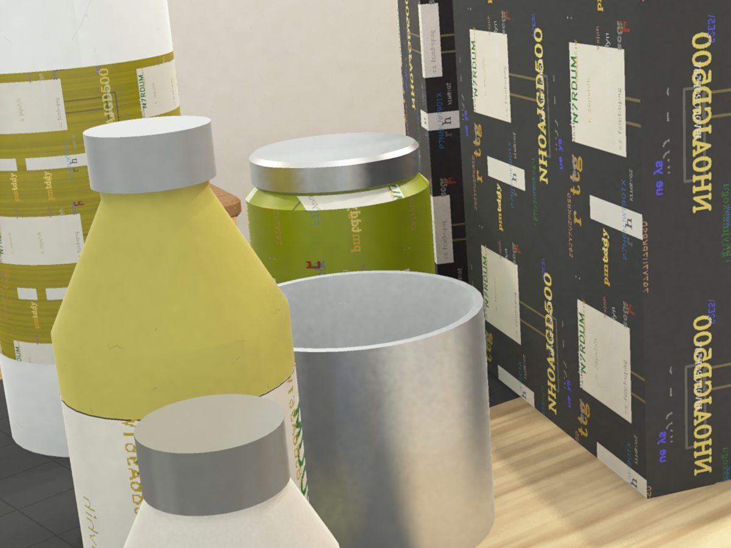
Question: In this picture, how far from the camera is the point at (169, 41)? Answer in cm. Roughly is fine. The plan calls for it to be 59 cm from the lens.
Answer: About 49 cm

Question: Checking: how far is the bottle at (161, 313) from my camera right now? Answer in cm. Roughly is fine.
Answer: About 27 cm

